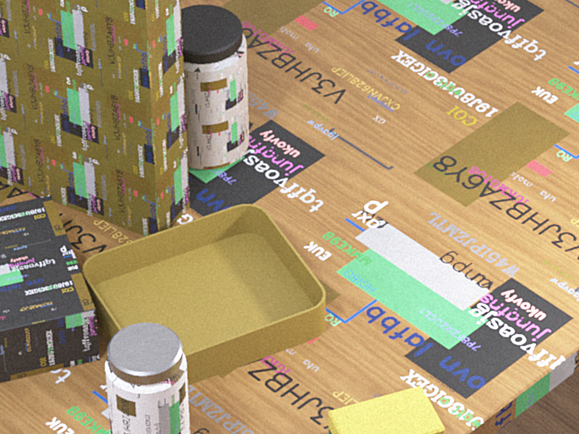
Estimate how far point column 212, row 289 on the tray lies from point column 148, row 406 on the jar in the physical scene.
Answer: 0.9 feet
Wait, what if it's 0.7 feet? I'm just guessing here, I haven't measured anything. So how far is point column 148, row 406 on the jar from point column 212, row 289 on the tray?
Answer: 0.9 feet
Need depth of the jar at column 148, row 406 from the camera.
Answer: 7.6 feet
